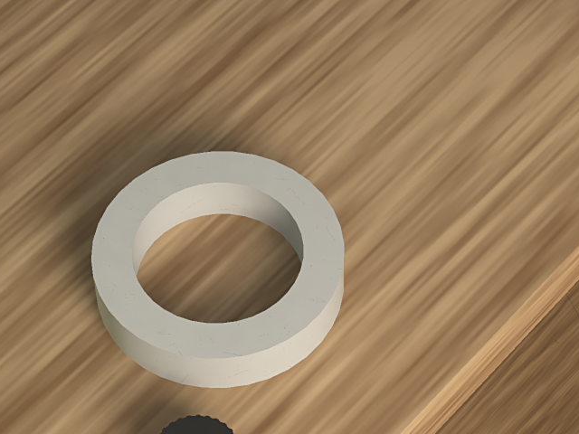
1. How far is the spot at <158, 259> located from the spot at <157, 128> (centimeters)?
Around 7.6 centimeters, point to point.
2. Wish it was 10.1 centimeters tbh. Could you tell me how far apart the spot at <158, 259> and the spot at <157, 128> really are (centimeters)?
I get 7.6 centimeters.
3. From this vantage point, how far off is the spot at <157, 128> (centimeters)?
99.6 centimeters or so.
